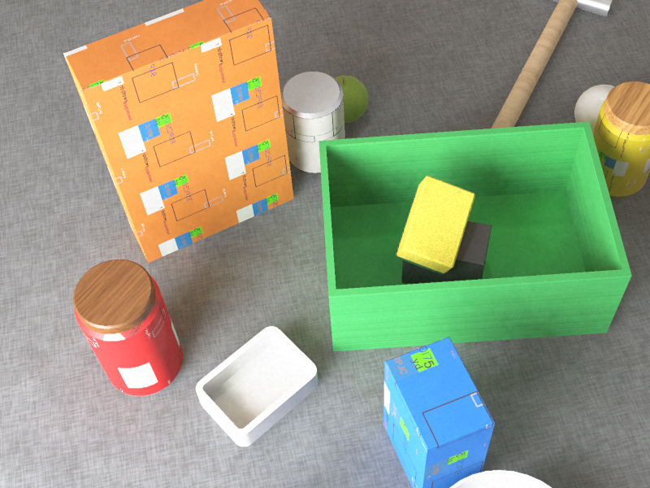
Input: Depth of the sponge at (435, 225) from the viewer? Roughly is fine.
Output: 98 centimeters
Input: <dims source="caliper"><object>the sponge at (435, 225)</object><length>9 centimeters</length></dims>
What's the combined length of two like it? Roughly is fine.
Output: 18 centimeters
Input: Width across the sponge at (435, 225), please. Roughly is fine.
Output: 6 centimeters
